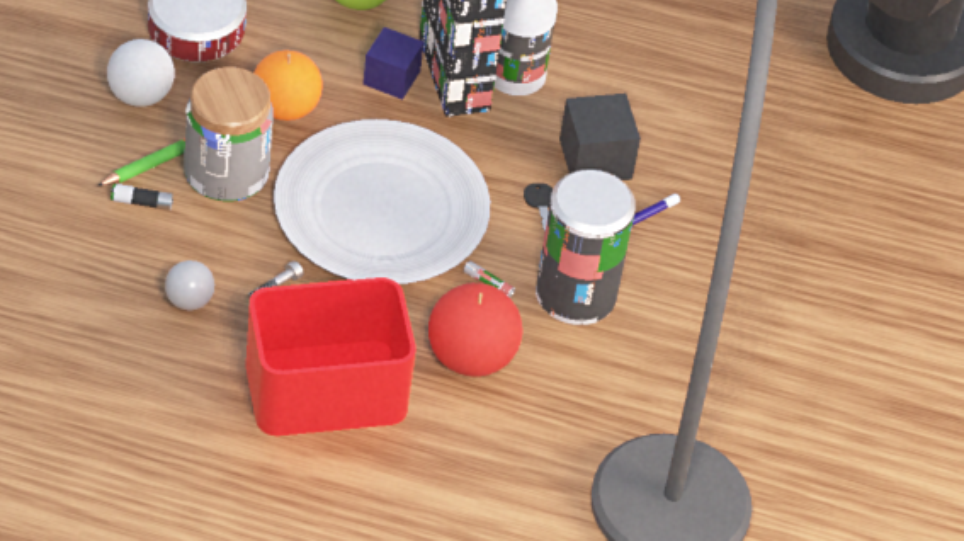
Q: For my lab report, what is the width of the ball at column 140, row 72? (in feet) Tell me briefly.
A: Something like 0.2 ft.
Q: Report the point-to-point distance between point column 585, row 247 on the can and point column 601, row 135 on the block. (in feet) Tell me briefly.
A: Roughly 0.6 ft in a straight line.
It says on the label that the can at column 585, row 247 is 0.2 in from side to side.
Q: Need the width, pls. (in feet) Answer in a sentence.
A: About 0.2 ft, going by the photo. Is 0.2 in a typo?
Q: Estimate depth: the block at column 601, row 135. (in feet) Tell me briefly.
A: Approximately 8.5 ft.
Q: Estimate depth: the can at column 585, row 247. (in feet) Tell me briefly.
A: Depth: 8 ft.
